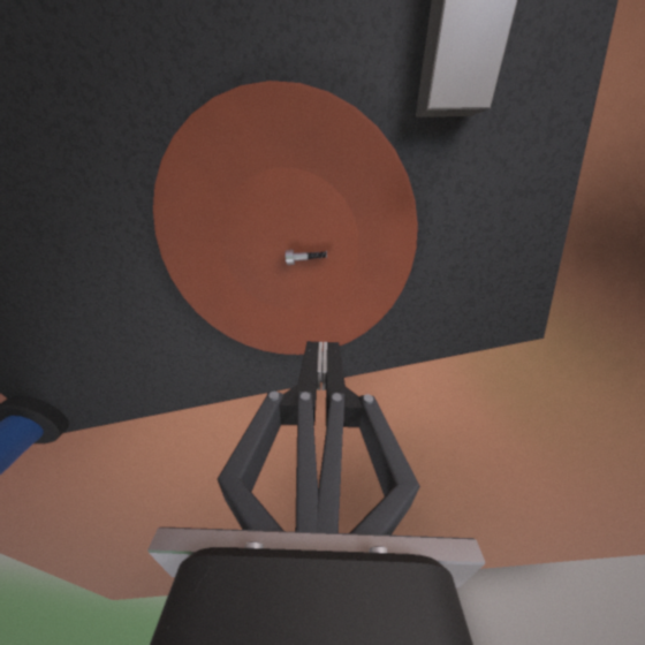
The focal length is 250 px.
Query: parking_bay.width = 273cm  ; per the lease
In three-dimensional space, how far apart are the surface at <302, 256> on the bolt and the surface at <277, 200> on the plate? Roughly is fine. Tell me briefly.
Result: About 5cm.
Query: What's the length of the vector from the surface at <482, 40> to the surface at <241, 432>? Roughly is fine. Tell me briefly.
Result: My estimate is 196cm.
